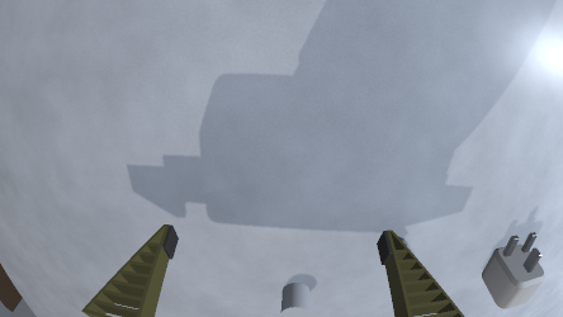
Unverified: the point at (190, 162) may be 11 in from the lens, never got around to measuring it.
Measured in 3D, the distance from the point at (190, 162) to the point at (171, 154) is 0.4 in.
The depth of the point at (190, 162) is 5 in.
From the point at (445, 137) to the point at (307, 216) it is 3.3 in.
